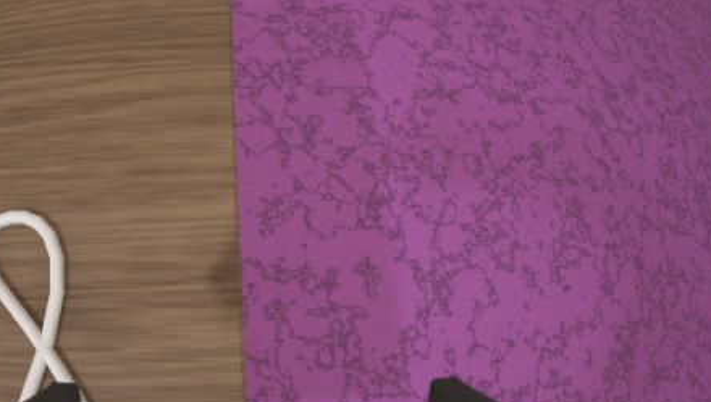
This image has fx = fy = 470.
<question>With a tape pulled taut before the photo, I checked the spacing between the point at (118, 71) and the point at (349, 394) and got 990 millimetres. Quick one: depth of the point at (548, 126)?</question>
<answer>The camera is 1512 millimetres from the point at (548, 126).</answer>
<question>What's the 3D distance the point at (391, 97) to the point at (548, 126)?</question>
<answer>Straight line: 564 millimetres.</answer>
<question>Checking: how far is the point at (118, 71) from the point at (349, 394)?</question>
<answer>Straight line: 990 millimetres.</answer>
